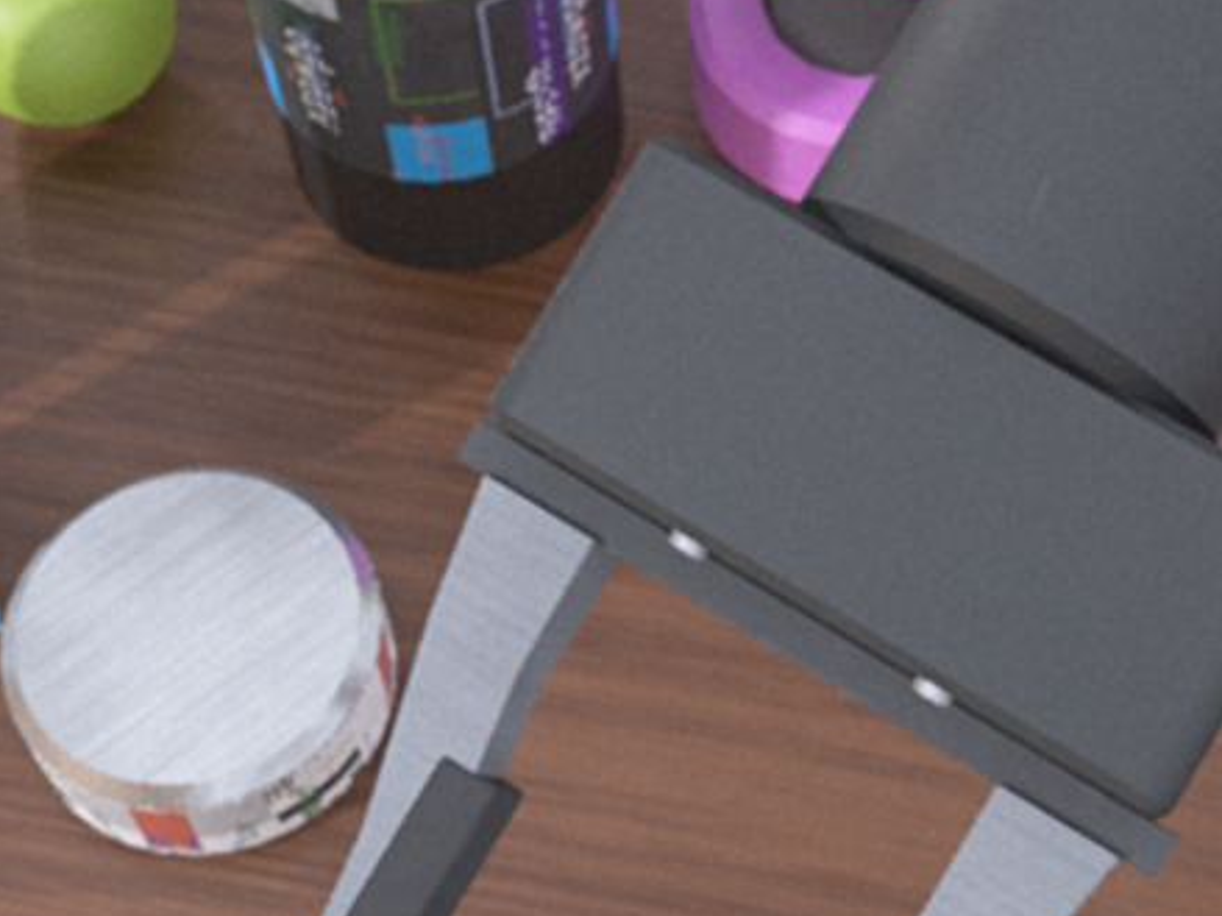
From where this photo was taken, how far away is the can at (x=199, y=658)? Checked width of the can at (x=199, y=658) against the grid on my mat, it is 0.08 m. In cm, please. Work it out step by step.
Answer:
Physical size ≈ 8.0 cm, as given
Edge pixels: (22, 732), (376, 590)
Size in pixels = √((376 - 22)² + (732 - 590)²) = 381 px
Focal length ≈ 2680 px
Distance = focal length × physical size / size in pixels = 2680 × 8.0 / 381 = 56.3 cm
